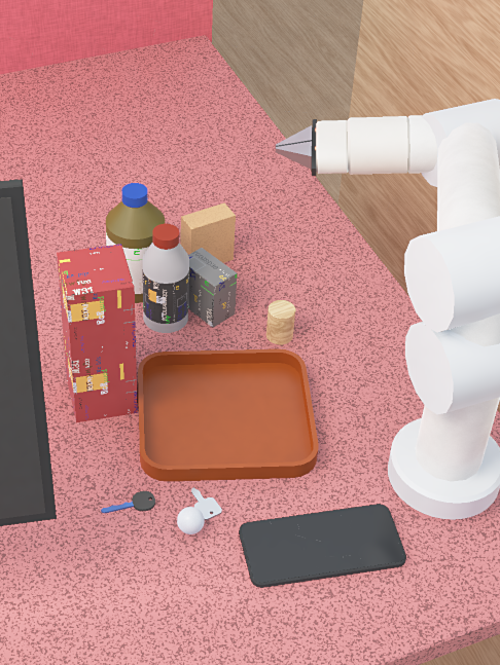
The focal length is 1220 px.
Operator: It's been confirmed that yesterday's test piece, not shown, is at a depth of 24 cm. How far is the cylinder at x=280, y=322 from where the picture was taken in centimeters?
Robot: 141.1
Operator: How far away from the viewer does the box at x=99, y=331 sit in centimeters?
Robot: 124.6
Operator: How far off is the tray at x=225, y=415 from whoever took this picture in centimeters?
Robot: 134.8
